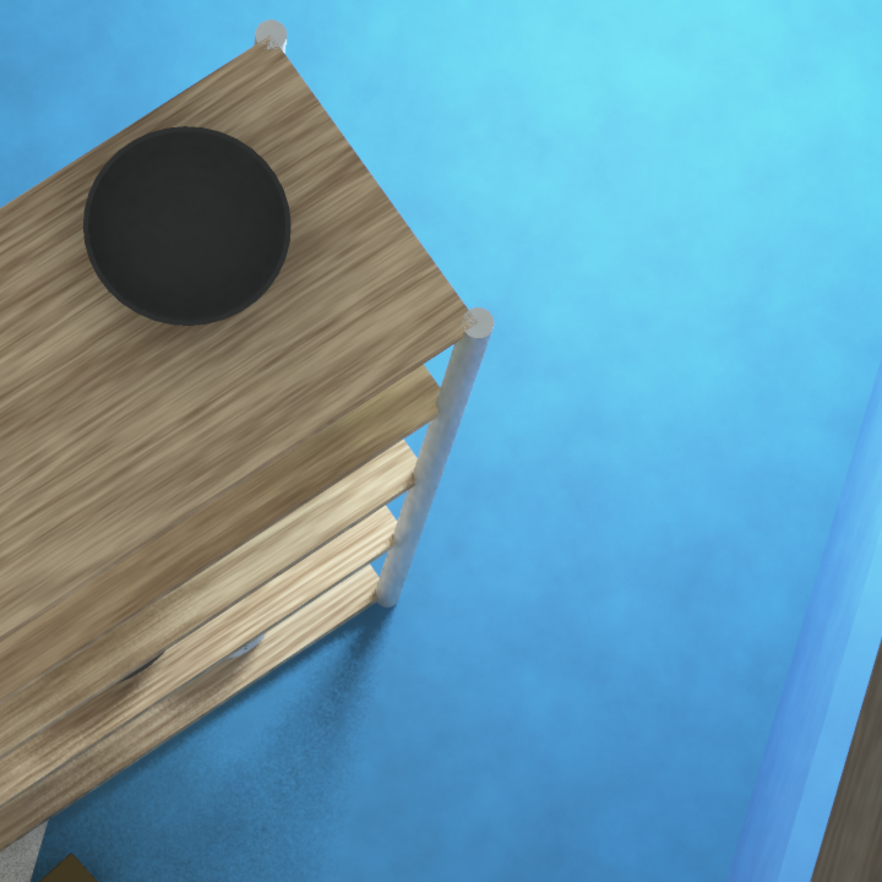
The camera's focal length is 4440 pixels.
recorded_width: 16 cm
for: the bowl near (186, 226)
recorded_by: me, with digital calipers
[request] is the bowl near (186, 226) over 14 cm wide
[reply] Yes.
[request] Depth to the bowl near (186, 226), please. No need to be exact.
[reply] 346 cm.
